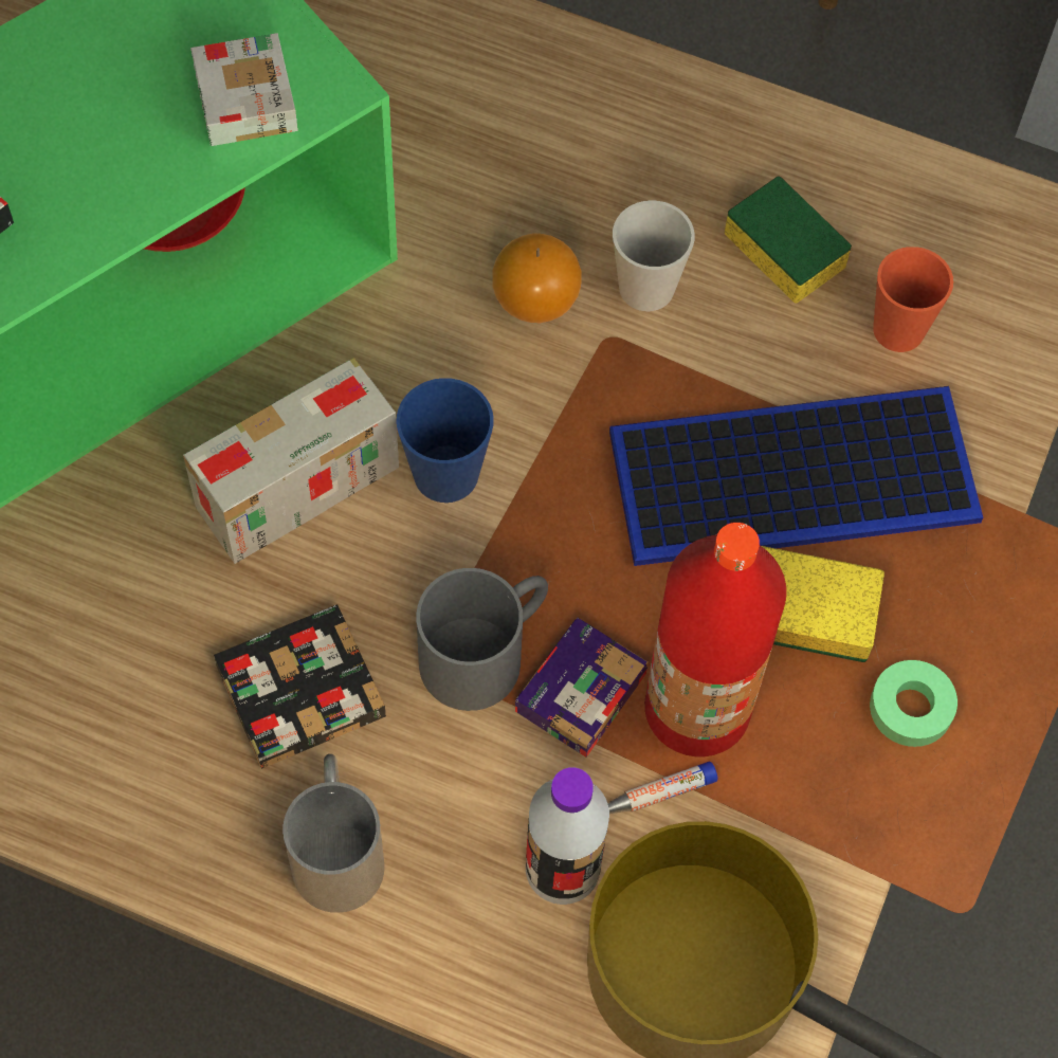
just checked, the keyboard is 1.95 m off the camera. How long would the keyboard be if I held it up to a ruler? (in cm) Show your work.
Depth ≈ 195.0 cm, as given
Edges: (621, 496), (966, 453)
Apparent span = sqrt((966 - 621)^2 + (496 - 453)^2) = 348 px
Focal length ≈ 2280 px
Physical span = depth * apparent span / focal length = 195.0 * 348 / 2280 = 29.8 cm
